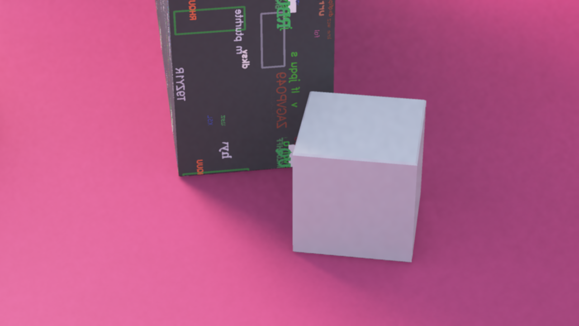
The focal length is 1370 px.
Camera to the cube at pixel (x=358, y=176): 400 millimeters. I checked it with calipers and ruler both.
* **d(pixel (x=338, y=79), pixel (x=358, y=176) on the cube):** 112 millimeters
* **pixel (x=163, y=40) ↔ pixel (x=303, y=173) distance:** 113 millimeters
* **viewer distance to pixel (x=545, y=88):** 500 millimeters
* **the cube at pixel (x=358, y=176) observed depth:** 400 millimeters
